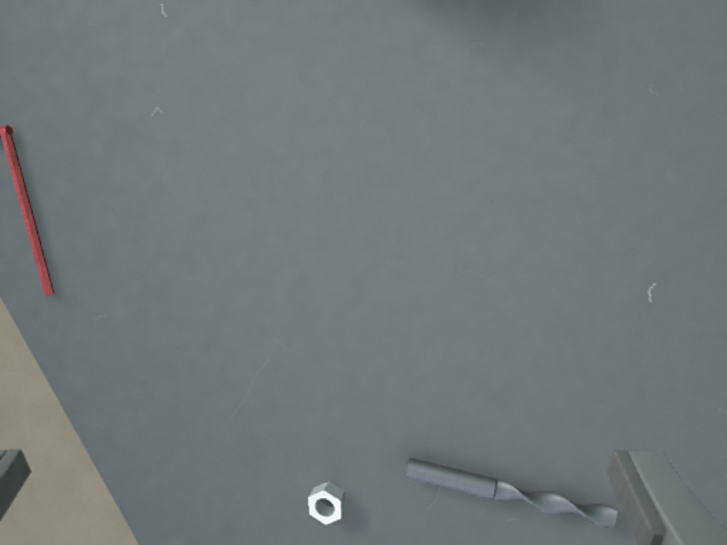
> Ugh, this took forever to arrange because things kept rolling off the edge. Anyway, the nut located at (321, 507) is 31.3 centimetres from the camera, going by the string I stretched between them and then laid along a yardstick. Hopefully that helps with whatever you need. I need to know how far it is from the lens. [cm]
31.3 centimetres from the camera.
